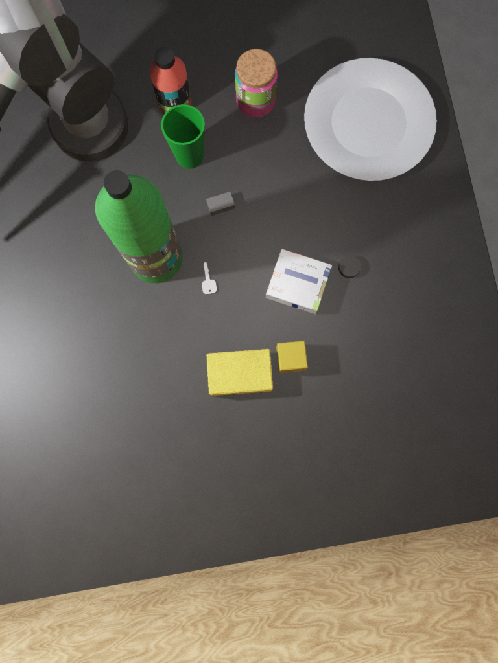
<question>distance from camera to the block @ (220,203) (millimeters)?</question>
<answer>Around 1041 mm</answer>
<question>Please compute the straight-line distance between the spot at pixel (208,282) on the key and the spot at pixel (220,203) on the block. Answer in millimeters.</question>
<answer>Around 133 mm</answer>
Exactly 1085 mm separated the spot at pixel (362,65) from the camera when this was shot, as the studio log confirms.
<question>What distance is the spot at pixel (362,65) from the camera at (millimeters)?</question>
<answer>1085 mm</answer>
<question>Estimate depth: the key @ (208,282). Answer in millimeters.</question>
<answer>Around 1033 mm</answer>
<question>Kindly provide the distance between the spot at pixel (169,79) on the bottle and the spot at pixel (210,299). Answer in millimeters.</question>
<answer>Around 348 mm</answer>
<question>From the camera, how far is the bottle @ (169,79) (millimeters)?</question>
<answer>Around 985 mm</answer>
